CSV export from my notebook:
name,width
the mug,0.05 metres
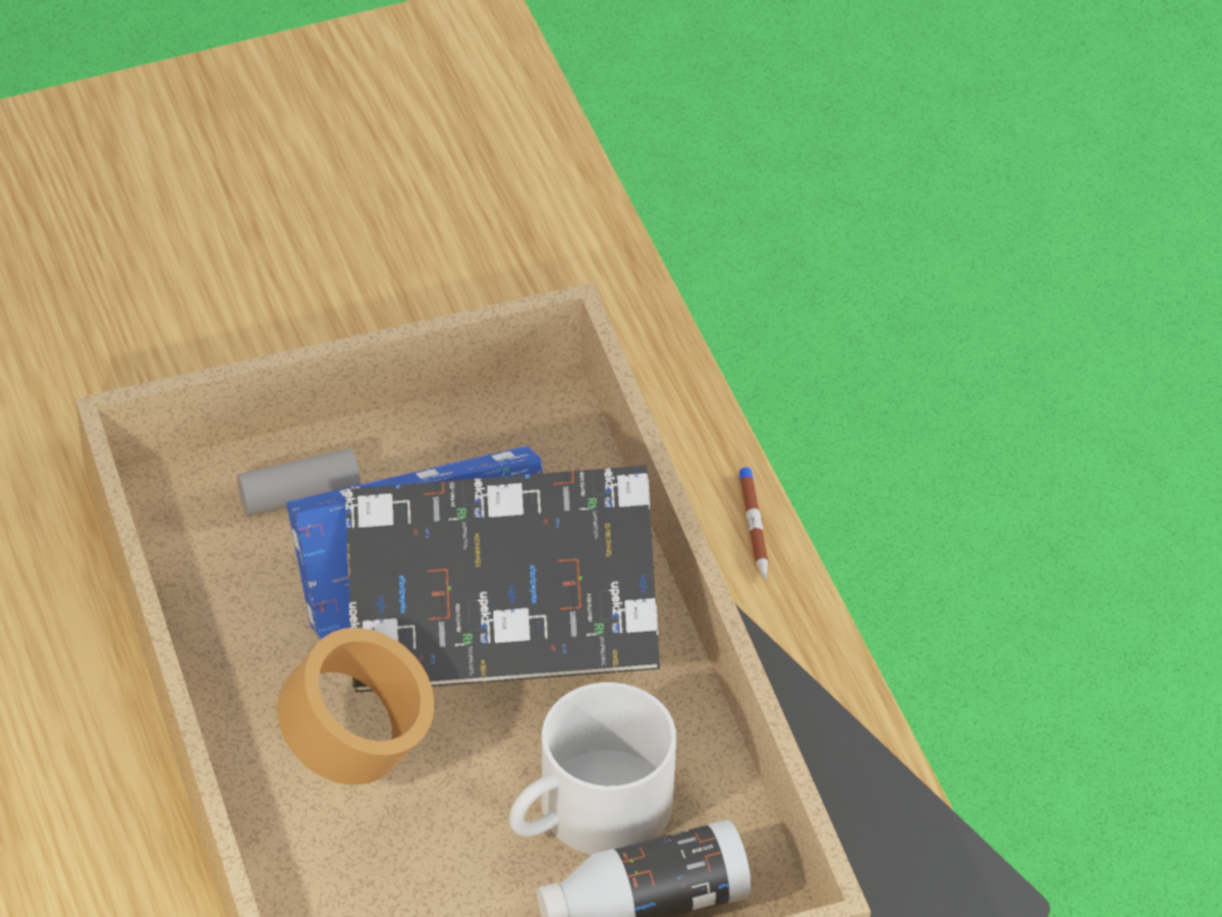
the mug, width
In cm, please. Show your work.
Physical size = 5.0 cm (your figure)
There's nothing to calculate: the width is 5.0 cm.
